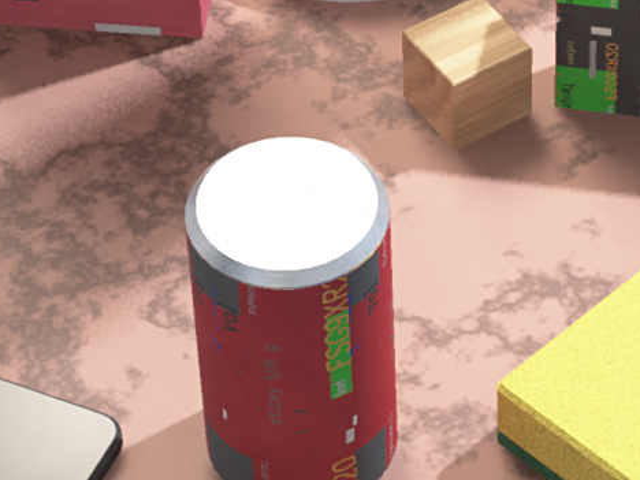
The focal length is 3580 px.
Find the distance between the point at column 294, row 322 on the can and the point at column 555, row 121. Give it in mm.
232 mm
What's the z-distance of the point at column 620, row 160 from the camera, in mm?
1324 mm
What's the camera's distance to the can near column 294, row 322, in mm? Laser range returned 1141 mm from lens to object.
1141 mm
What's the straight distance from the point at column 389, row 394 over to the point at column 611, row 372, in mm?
78 mm
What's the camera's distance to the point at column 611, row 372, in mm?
1215 mm
